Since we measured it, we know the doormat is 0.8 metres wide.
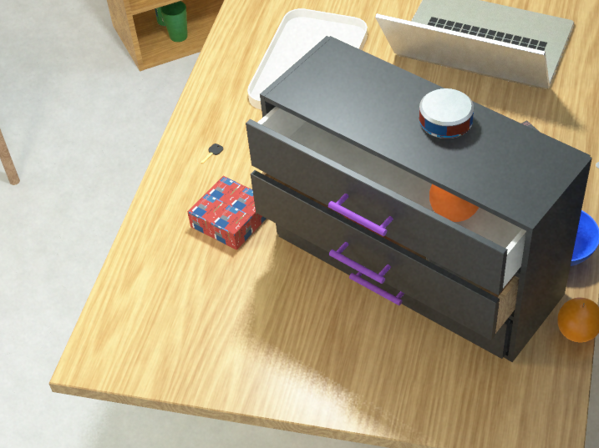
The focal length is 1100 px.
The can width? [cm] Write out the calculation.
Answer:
Depth ≈ 170.9 cm
Edge pixels: (419, 113), (473, 113)
Size in pixels = 473 - 419 = 54 px
Real size = depth × size in pixels / focal length = 170.9 × 54 / 1100 = 8.4 cm
